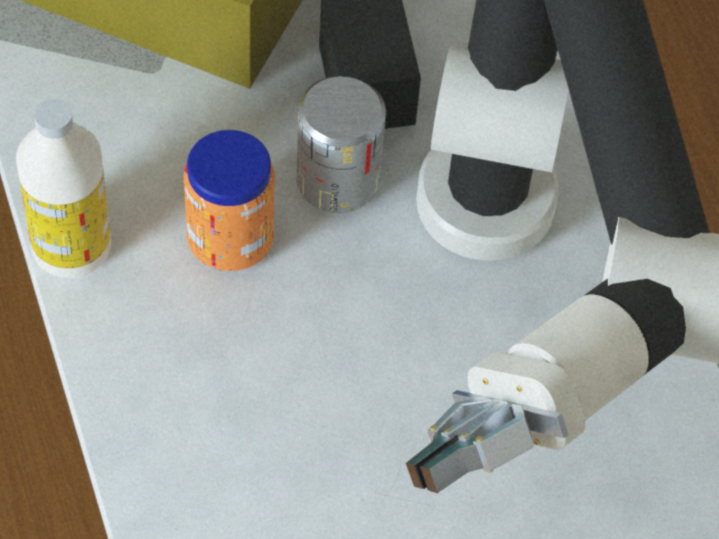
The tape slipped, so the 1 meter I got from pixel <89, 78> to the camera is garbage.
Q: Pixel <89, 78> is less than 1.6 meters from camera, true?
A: No
